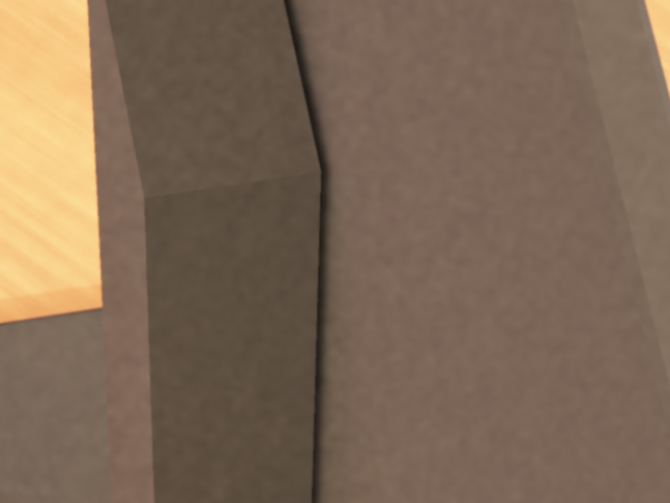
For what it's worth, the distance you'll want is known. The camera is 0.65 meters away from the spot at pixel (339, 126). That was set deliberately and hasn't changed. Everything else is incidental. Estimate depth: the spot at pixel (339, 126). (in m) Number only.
0.65

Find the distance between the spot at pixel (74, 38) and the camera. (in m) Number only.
1.001

